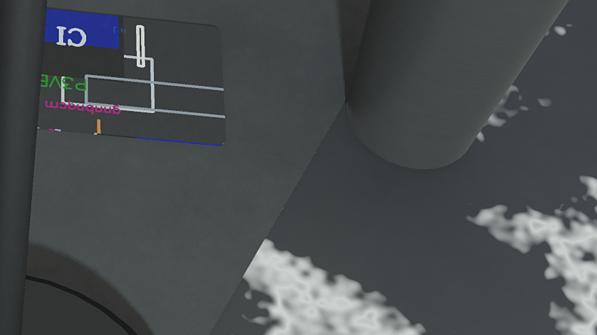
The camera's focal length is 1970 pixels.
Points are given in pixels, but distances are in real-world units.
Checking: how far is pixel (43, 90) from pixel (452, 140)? Approximately 0.141m
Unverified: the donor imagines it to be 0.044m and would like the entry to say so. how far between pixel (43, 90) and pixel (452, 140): Approximately 0.141m
